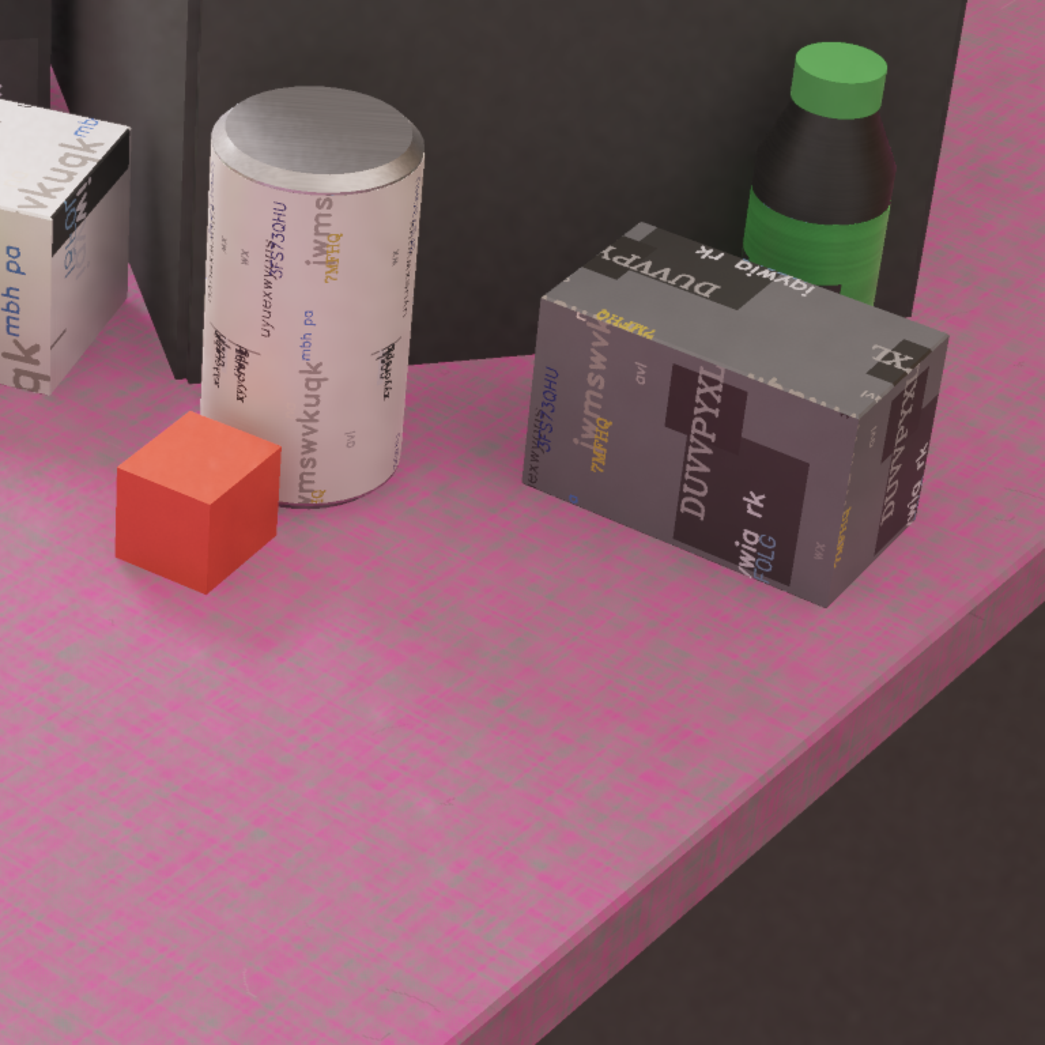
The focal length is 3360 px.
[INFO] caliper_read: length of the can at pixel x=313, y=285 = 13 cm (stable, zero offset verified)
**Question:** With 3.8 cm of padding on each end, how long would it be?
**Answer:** It works out to 20.6 cm.

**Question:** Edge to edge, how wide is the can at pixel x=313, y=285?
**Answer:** 6.3 cm wide.

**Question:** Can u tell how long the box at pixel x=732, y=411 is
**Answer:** 12.9 cm.

